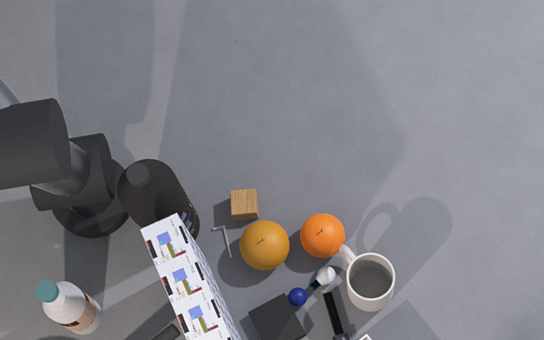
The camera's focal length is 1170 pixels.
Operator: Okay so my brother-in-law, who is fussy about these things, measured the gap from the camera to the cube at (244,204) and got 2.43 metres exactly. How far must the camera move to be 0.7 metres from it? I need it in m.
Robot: 1.73 metres
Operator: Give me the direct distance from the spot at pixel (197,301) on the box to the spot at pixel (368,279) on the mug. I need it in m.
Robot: 0.5 metres
